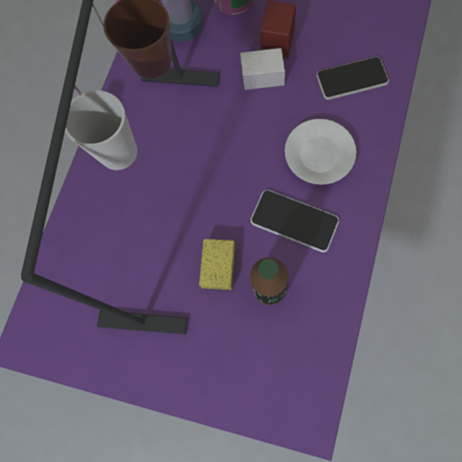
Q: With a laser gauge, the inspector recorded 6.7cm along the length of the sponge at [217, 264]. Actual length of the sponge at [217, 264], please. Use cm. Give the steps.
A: True span: about 6.7 cm (as stated)
No estimate is needed, so the answer is 6.7 cm.
